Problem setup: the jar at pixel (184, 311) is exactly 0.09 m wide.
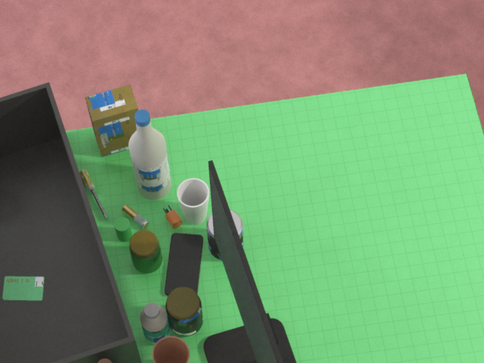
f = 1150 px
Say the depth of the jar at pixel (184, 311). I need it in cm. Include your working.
Real size: about 9.0 cm, as given
Endpoints: (166, 313), (201, 309)
Size in pixels = sqrt((201 - 166)^2 + (313 - 309)^2) = 35 px
Distance from the camera = focal length * real size / size in pixels = 1150 * 9.0 / 35 = 295.7 cm
